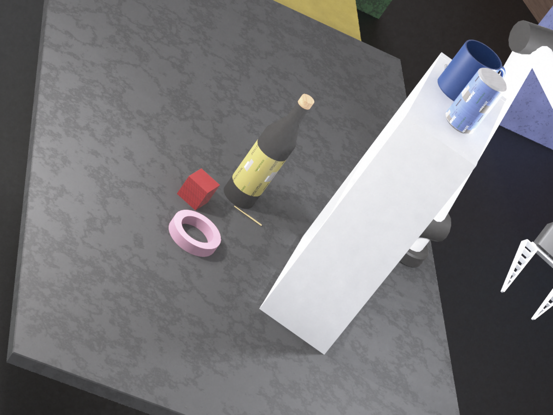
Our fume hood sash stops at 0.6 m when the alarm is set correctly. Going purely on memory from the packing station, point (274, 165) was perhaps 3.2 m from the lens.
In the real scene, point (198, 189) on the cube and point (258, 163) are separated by 0.15 m, point to point.
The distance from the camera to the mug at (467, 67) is 3.52 m.
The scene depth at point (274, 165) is 3.87 m.
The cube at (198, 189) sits 3.82 m from the camera.
